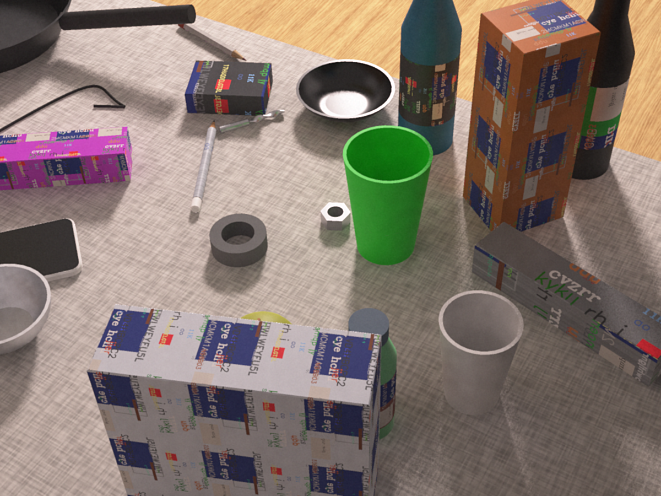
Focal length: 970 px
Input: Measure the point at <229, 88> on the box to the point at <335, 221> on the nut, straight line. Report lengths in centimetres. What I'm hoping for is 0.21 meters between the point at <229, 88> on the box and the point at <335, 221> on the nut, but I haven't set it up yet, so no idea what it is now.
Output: 23.4 cm
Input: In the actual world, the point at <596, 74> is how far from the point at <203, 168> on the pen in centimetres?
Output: 40.3 cm
